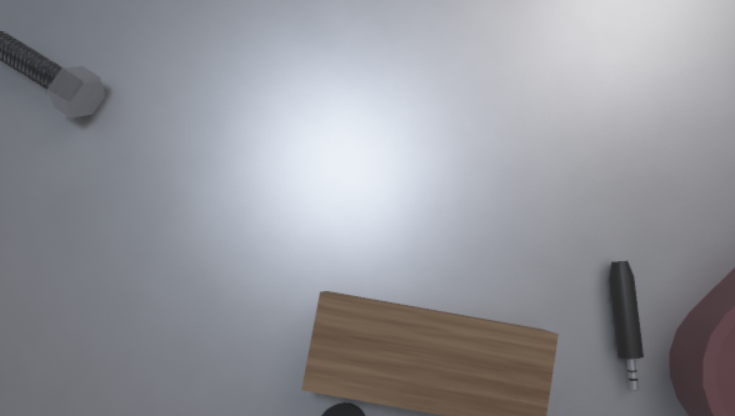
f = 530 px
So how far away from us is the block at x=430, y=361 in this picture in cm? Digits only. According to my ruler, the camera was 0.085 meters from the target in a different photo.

20.3

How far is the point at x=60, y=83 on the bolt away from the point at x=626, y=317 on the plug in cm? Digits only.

25.6

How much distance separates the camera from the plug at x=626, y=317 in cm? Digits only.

21.5

